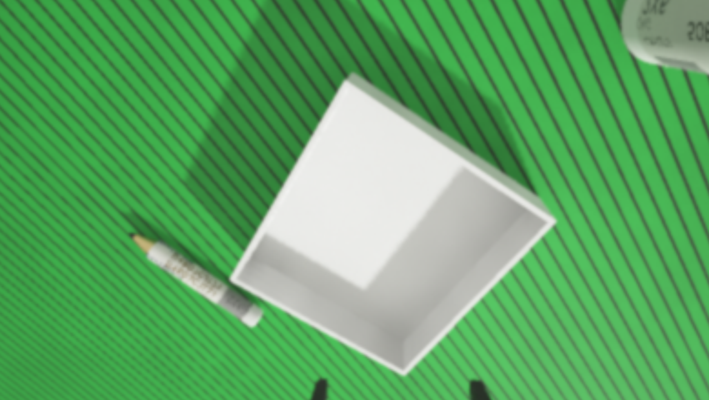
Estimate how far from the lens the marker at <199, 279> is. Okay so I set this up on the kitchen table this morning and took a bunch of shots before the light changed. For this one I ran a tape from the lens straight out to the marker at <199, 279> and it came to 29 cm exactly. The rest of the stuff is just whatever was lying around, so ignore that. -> 29 cm
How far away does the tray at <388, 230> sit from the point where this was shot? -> 26.8 cm
